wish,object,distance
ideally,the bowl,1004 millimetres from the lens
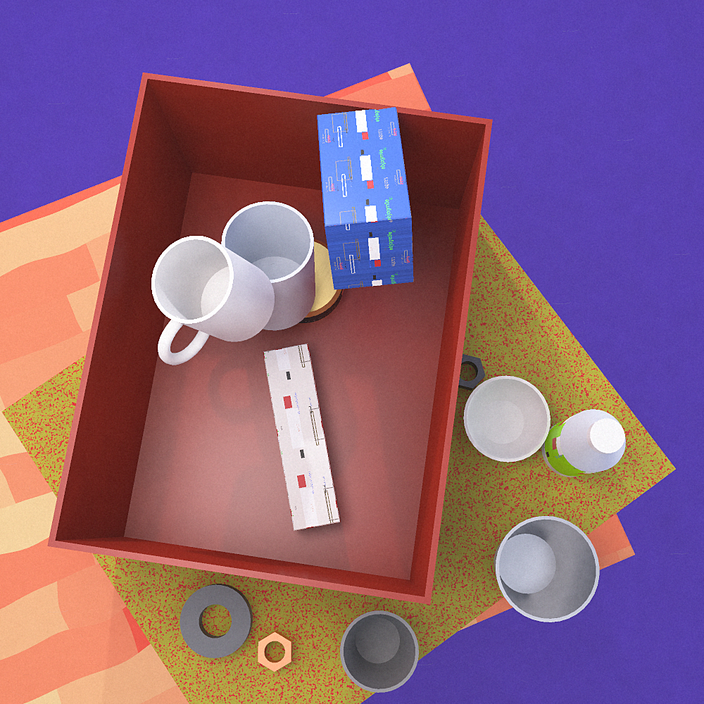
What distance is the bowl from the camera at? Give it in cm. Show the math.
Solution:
Physical size ≈ 8.5 cm
Edges: (464, 418), (550, 418)
Apparent size = 550 - 464 = 86 px
Focal length ≈ 940 px
Distance = focal length × physical size / apparent size = 940 × 8.5 / 86 = 92.9 cm
